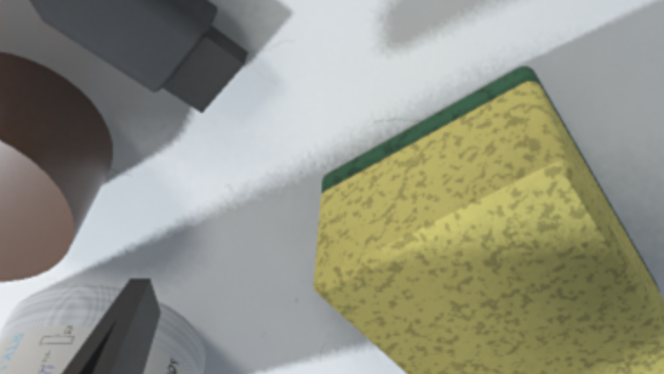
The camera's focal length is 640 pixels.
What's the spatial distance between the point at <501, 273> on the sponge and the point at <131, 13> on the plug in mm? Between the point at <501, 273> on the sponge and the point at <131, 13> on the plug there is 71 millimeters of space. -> Straight line: 71 mm.
